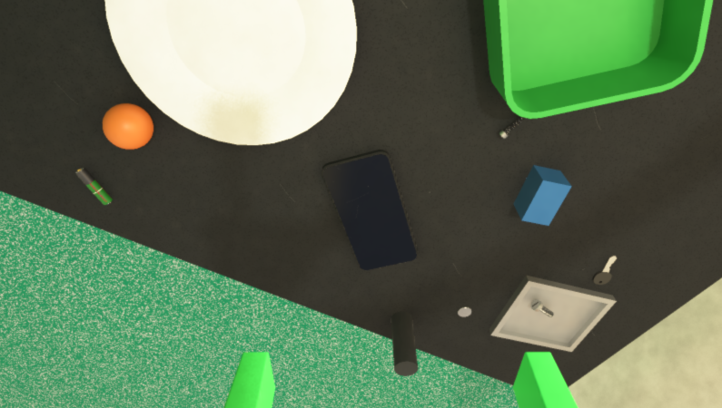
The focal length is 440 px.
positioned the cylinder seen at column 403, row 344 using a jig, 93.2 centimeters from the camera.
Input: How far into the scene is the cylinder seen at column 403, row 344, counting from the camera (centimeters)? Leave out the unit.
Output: 93.2
